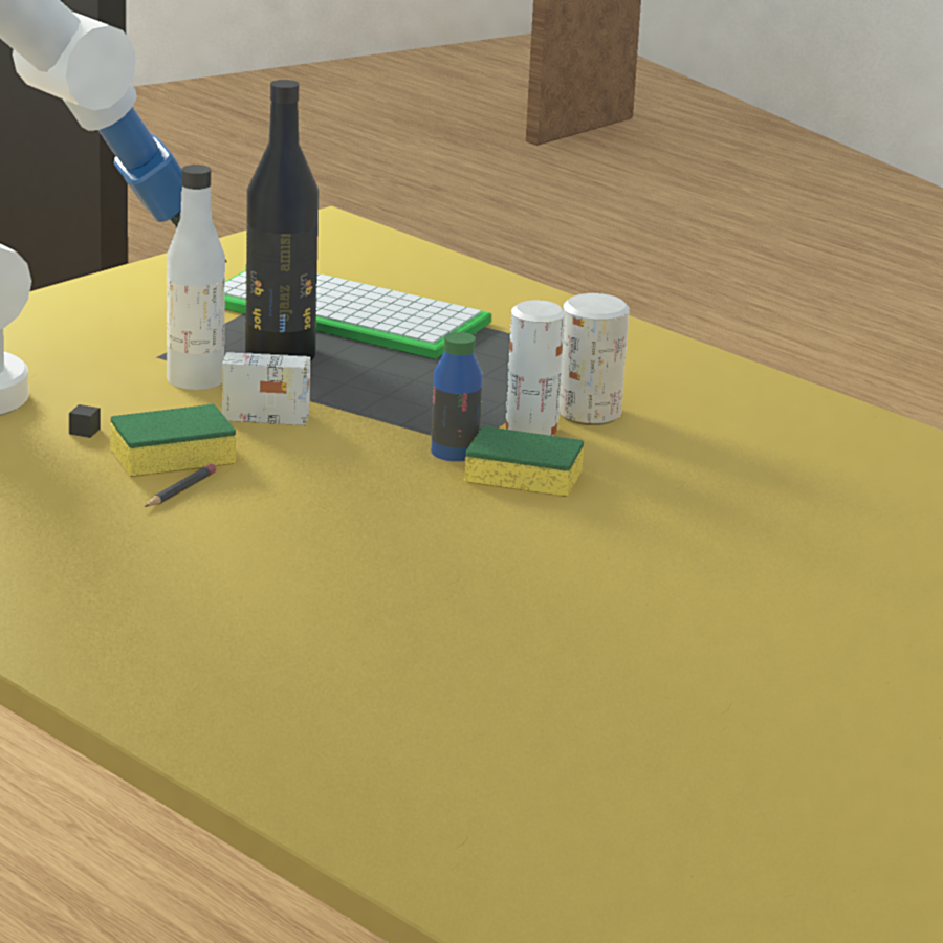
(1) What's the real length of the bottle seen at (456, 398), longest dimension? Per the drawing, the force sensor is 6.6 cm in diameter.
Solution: 13 cm
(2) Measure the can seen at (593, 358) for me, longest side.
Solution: 13 cm
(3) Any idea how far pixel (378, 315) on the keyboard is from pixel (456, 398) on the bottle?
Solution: 36 cm
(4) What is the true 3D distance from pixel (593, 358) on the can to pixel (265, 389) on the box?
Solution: 33 cm
